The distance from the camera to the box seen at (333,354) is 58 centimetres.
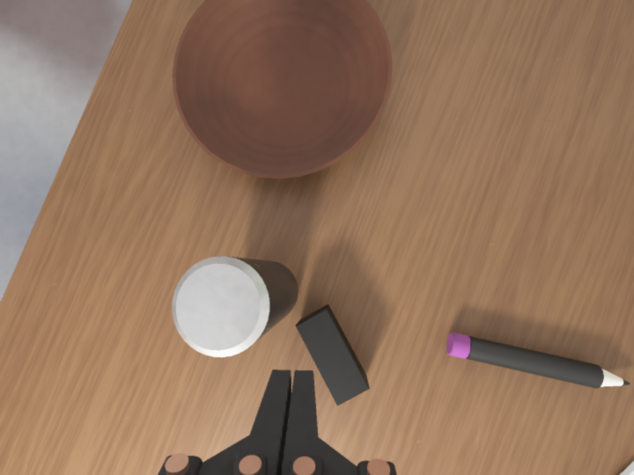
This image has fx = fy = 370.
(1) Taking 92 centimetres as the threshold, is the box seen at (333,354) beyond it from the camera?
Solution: No.
